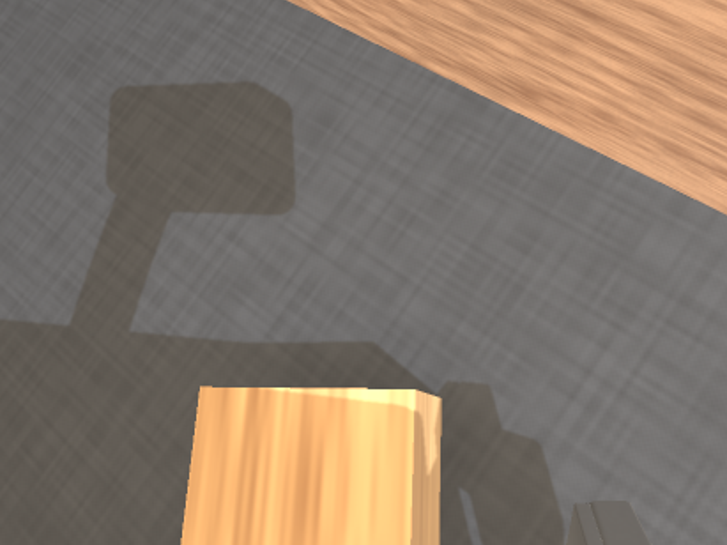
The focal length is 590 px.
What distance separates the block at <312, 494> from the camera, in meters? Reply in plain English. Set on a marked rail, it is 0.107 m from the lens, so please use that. The distance from the camera to the block at <312, 494> is 0.107 m.
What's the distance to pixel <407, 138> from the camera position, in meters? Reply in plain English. The depth of pixel <407, 138> is 0.148 m.
